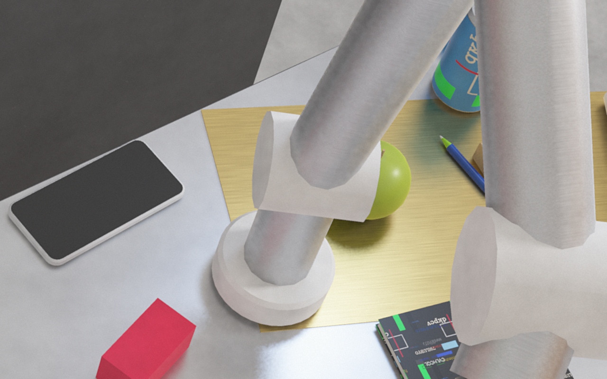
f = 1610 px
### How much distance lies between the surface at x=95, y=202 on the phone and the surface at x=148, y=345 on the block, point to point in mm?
174

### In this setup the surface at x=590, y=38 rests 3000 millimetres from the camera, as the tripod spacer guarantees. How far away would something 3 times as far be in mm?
9000

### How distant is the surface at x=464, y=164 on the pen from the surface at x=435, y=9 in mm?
586

